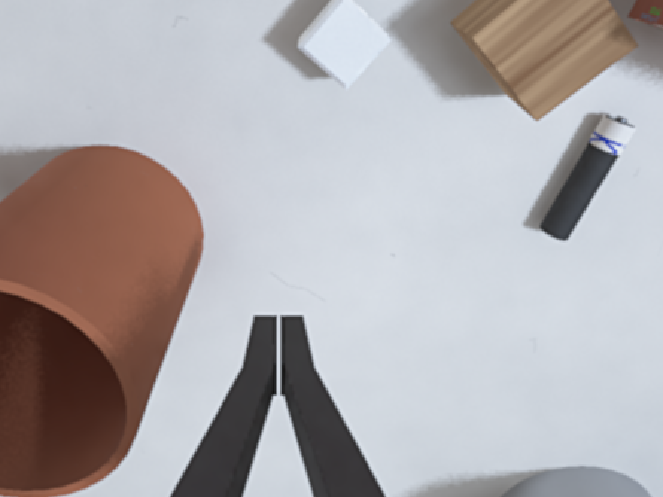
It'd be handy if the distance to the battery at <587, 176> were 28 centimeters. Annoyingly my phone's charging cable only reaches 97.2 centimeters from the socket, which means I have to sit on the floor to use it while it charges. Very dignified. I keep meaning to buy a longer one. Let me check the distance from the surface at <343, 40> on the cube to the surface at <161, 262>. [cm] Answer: 8.5 centimeters
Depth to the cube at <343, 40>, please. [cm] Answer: 17.8 centimeters
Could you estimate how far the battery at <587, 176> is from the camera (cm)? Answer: 21 centimeters
